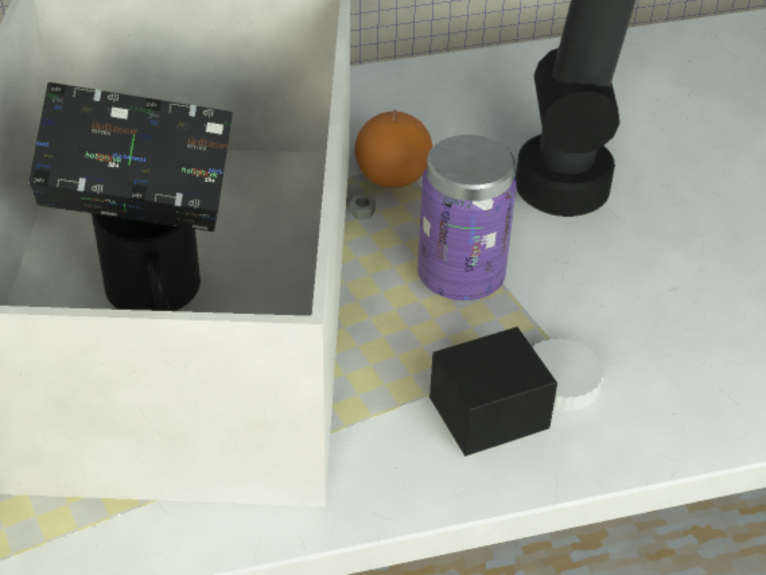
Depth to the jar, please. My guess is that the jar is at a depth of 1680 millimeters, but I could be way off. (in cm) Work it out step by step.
Physical span ≈ 6.6 cm
Edges: (420, 212), (510, 221)
Apparent span = √((510 - 420)² + (221 - 212)²) = 90 px
Focal length ≈ 1260 px
Depth = focal length × physical span / apparent span = 1260 × 6.6 / 90 = 92.4 cm
